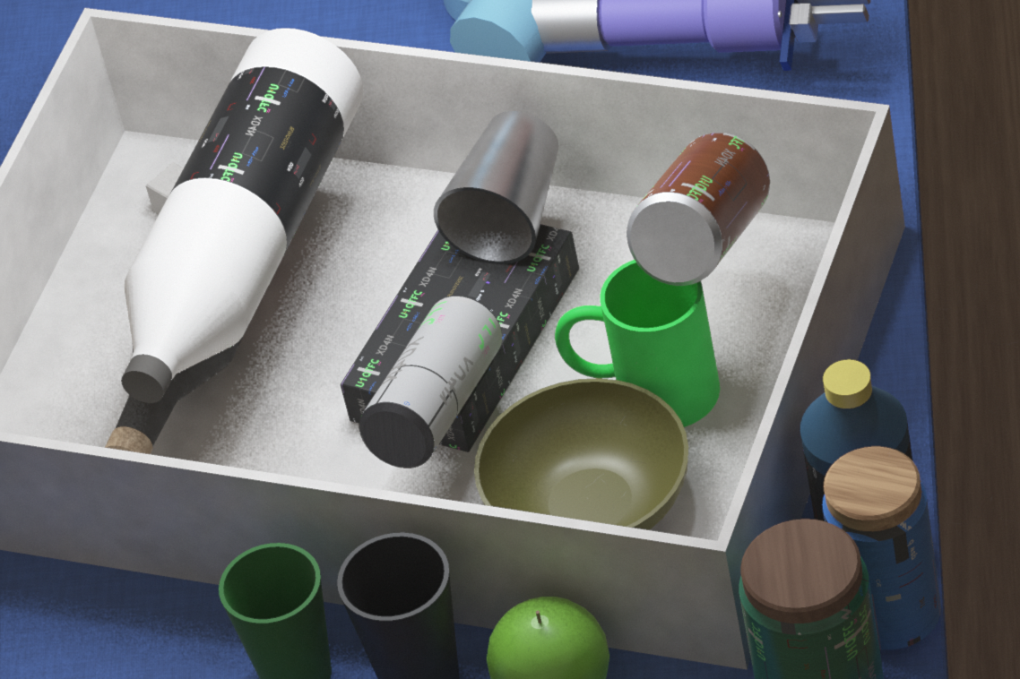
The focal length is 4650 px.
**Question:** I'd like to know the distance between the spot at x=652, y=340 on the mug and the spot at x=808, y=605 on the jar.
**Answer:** approx 0.3 m

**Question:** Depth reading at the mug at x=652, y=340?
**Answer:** The camera is 3.08 m from the mug at x=652, y=340.

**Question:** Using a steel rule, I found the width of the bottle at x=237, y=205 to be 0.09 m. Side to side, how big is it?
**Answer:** It's 0.09 m.

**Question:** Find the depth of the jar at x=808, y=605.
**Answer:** 2.94 m from the camera.

